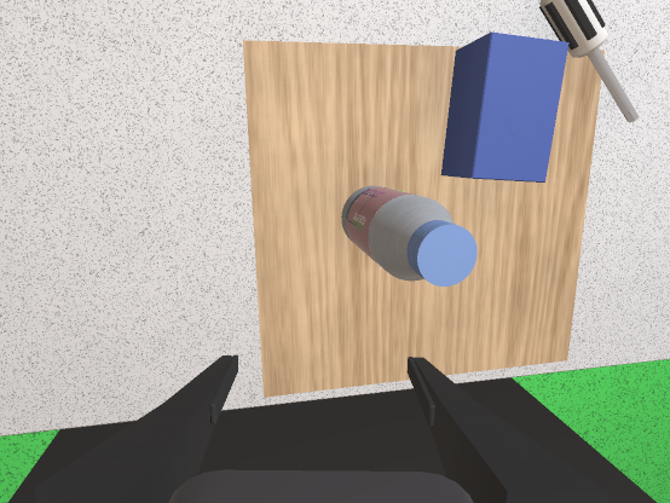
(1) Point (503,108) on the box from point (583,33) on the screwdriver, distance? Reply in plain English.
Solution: About 0.093 m, straight-line.
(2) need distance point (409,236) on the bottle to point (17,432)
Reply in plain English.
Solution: Somewhere around 0.318 m.
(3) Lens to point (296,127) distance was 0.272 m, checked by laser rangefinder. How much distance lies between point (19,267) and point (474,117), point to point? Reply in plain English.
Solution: Straight line: 0.321 m.
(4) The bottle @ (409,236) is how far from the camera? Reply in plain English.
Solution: 0.194 m.
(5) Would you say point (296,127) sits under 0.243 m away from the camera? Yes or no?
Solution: No
